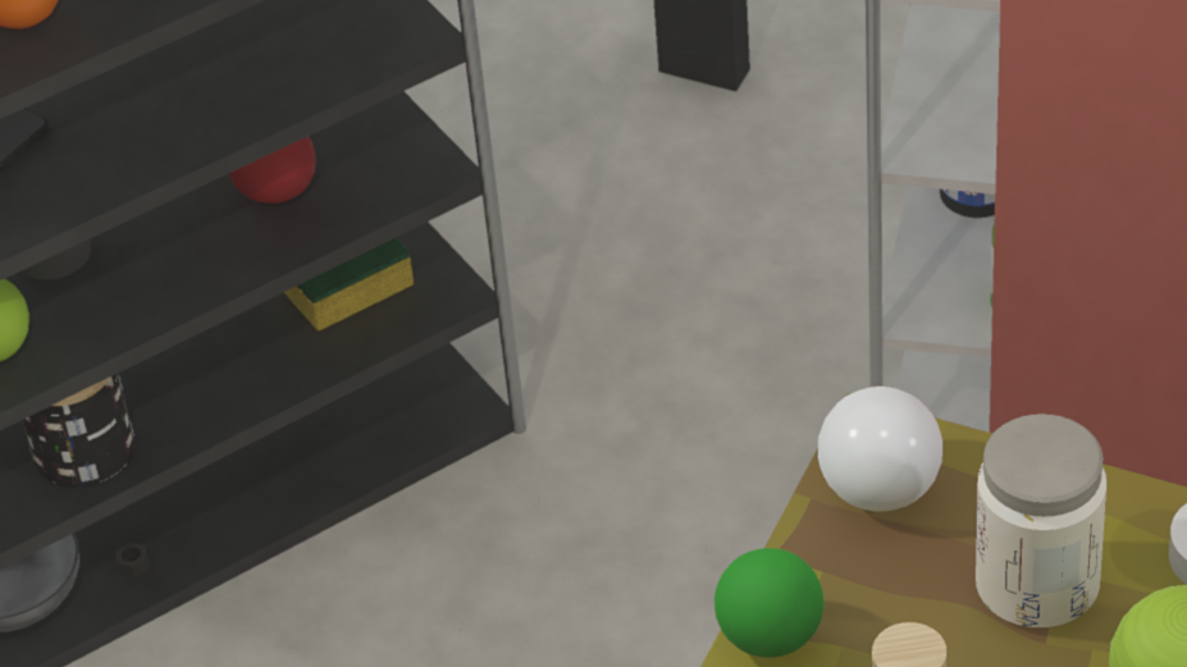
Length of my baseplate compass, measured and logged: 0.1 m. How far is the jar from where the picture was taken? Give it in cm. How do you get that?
Actual span ≈ 11.3 cm
Edge pixels: (1038, 626), (1043, 415)
Span in pixels = √((1043 − 1038)² + (626 − 415)²) = 211 px
Focal length ≈ 3420 px
Depth = focal length × actual span ÷ span in pixels = 3420 × 11.3 ÷ 211 = 183.2 cm
